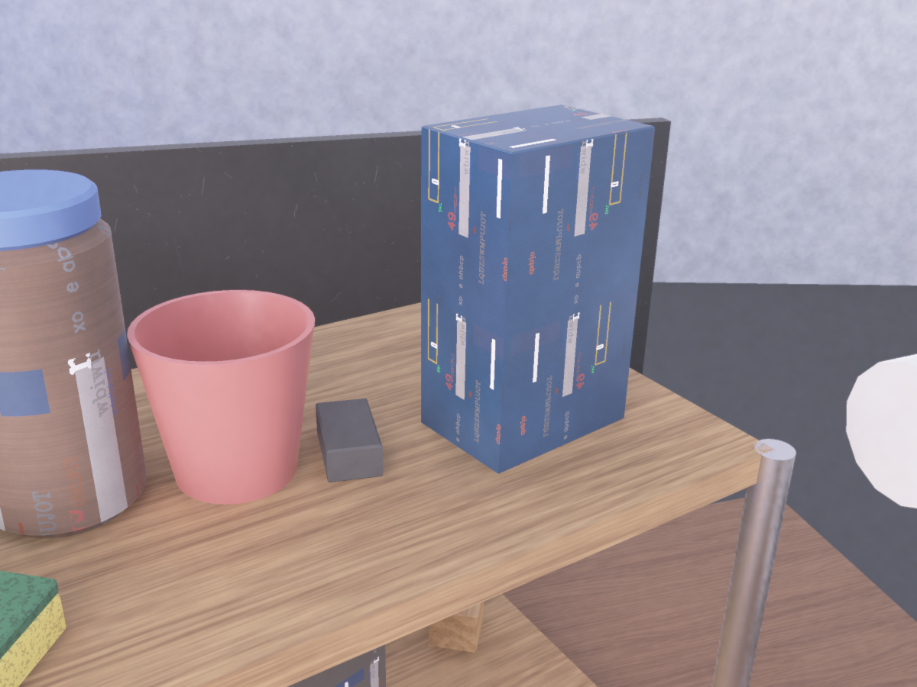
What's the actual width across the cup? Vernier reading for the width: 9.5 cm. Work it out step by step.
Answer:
Physical span ≈ 9.5 cm (as stated)
There's nothing to calculate: the width is 9.5 cm.
